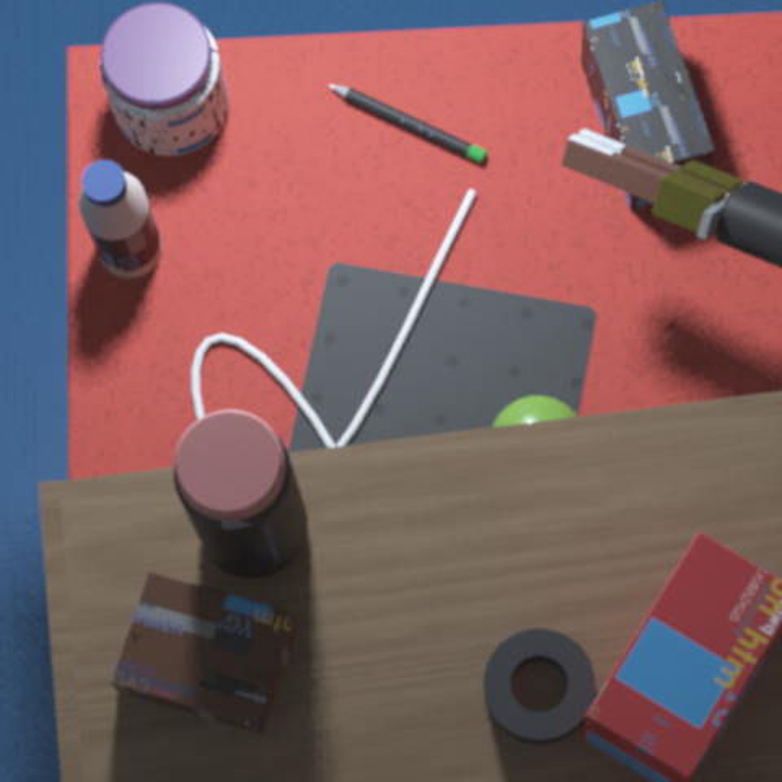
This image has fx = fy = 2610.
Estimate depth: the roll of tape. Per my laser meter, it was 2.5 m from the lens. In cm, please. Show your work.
Depth ≈ 250.0 cm (your figure)
There's nothing to calculate: the depth is 250.0 cm.
